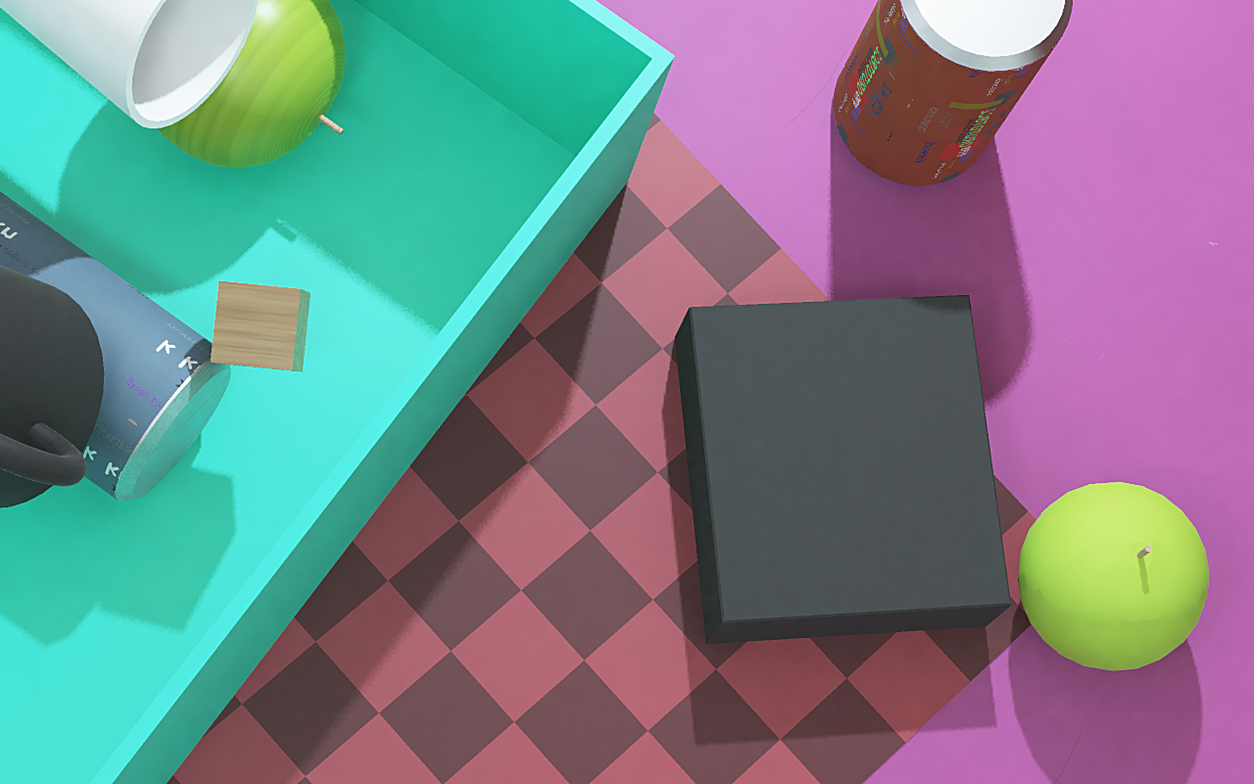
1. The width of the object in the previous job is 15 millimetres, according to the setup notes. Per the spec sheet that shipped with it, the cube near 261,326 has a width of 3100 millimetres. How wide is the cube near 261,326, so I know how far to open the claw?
Roughly 32 millimetres. The 3100 millimetres figure must have the wrong number or unit.
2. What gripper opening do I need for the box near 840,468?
114 millimetres.
